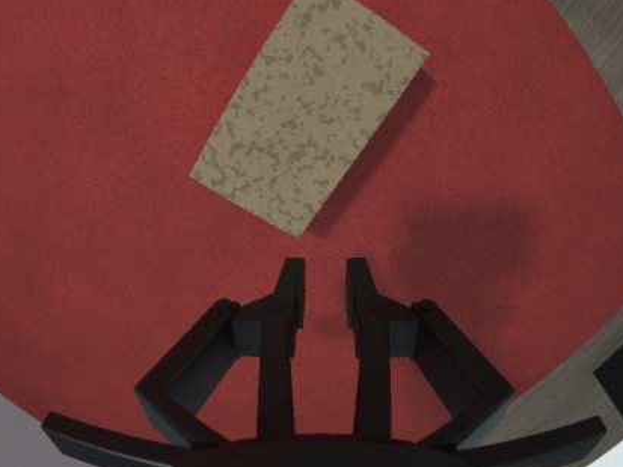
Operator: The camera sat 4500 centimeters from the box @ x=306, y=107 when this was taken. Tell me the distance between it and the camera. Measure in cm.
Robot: That 4500 centimeters doesn't fit this picture. I'd estimate 16 centimeters.
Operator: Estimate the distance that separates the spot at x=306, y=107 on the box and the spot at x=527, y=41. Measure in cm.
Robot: About 14.7 centimeters.
